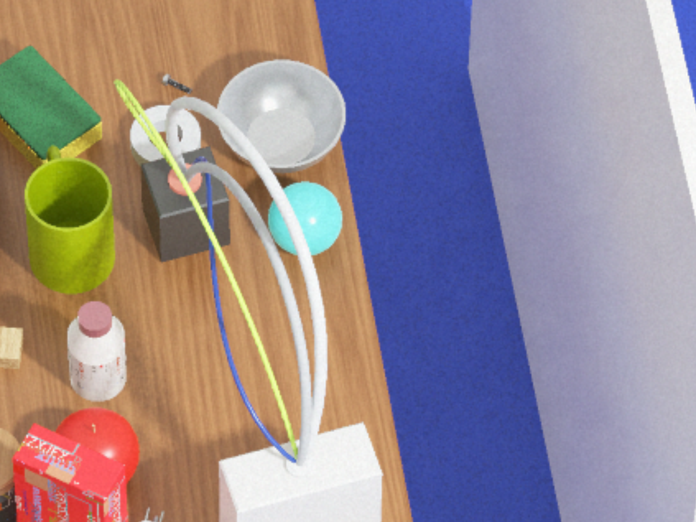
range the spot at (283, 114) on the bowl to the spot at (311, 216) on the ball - 0.16 m
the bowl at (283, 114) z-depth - 4.87 m
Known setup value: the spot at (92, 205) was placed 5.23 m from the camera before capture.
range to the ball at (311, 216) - 5.2 m
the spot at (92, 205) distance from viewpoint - 5.23 m
